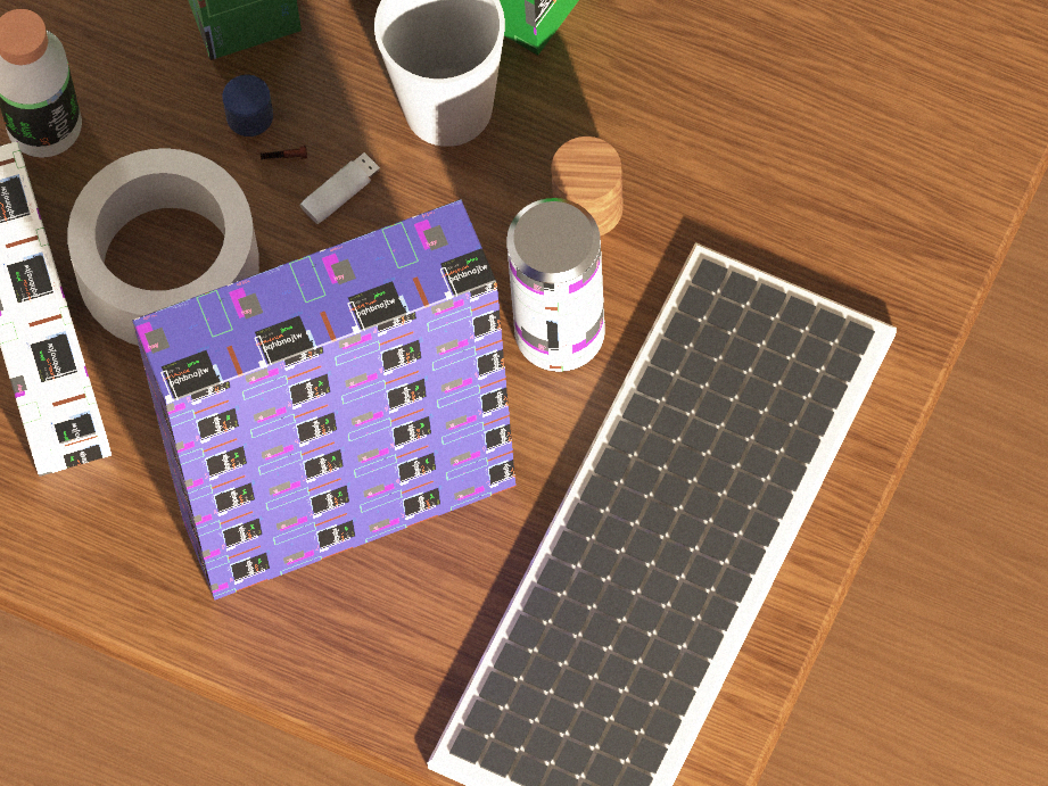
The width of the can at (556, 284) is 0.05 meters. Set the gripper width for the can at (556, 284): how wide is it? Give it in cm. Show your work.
Actual size = 5.0 cm (your figure)
There's nothing to calculate: the width is 5.0 cm.
